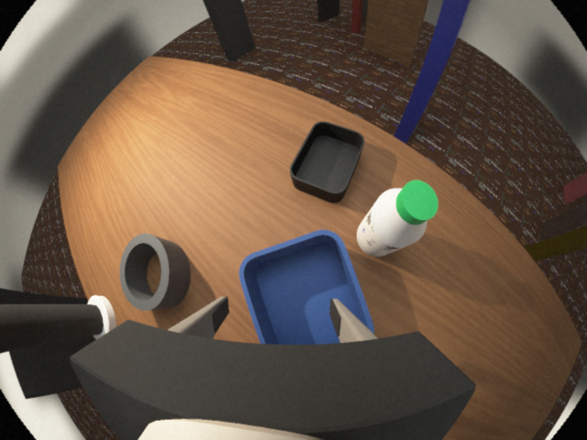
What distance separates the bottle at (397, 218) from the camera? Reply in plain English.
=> The distance between the lens and the bottle at (397, 218) is 14.3 cm.
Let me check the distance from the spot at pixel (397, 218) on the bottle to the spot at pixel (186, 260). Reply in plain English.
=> A straight line from the spot at pixel (397, 218) on the bottle to the spot at pixel (186, 260) would be 25.8 cm long.
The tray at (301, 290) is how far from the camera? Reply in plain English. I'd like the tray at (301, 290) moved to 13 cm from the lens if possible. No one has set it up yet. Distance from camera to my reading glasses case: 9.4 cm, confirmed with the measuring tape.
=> Along the camera's viewing axis, the tray at (301, 290) is 23.5 cm out.
